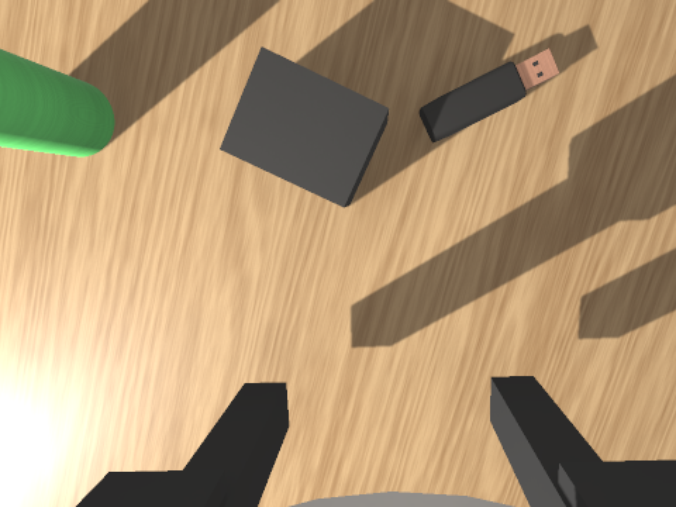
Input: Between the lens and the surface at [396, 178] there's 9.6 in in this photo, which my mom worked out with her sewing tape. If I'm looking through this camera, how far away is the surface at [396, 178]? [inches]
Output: No need to estimate: it's 9.6 in.
